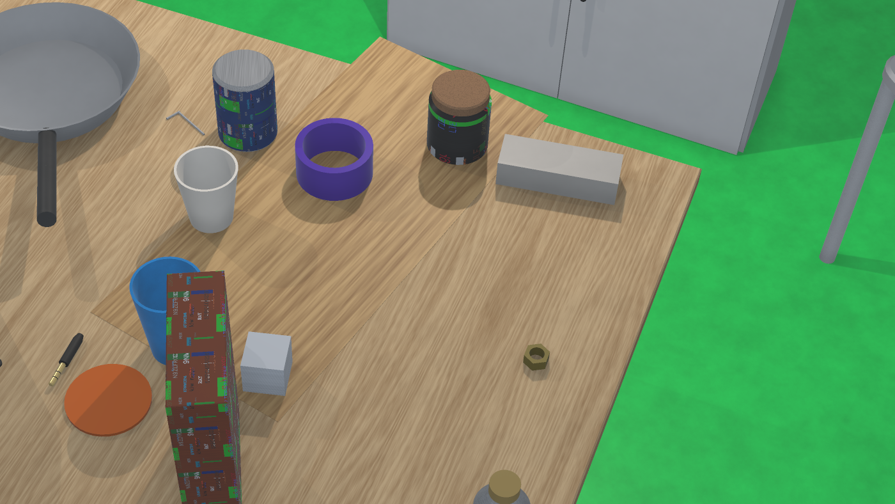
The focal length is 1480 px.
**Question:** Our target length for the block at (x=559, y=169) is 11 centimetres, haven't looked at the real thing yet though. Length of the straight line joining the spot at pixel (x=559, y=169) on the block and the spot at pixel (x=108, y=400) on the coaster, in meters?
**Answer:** About 0.6 m.

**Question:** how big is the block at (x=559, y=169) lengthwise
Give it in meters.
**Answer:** About 0.15 m.

